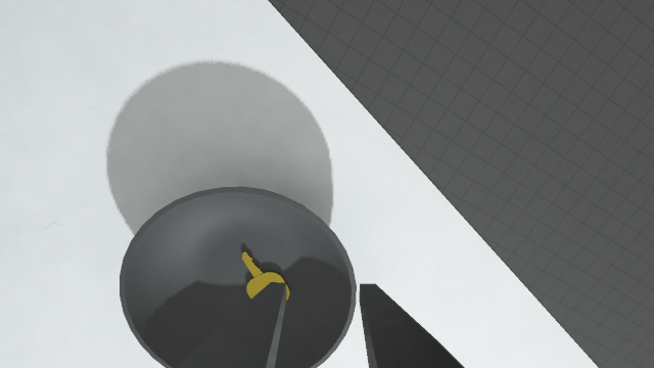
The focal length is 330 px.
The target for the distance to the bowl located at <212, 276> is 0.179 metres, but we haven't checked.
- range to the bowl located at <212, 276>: 0.219 metres
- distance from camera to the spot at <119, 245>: 0.215 metres
